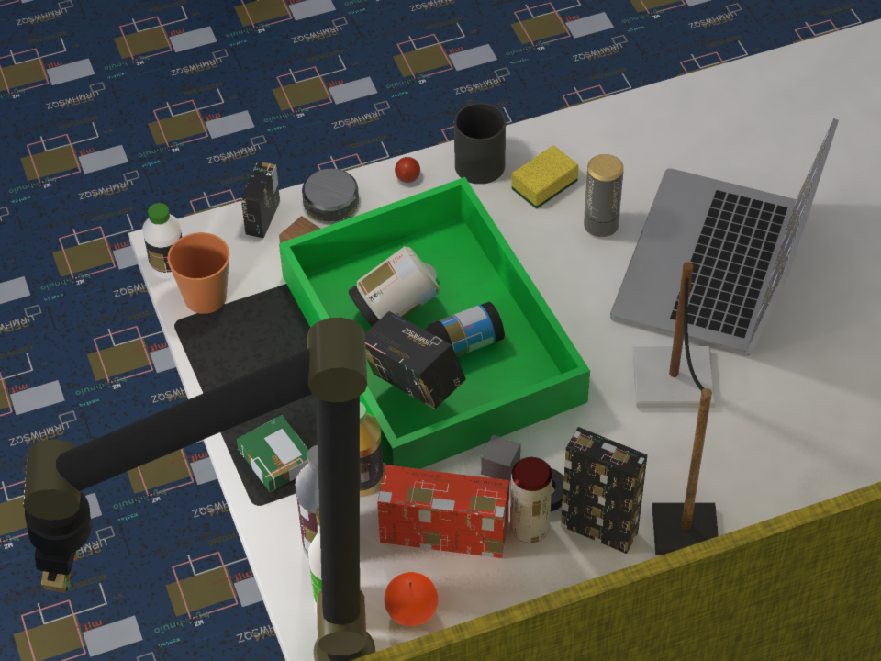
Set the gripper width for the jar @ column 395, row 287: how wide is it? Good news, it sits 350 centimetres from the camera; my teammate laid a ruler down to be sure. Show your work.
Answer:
Distance = 350.0 cm, as given
Edges: (361, 313), (425, 267)
Size in the image = √((425 − 361)² + (313 − 267)²) = 79 px
Focal length ≈ 2030 px
Physical size = distance × size in the image / focal length = 350.0 × 79 / 2030 = 13.6 cm
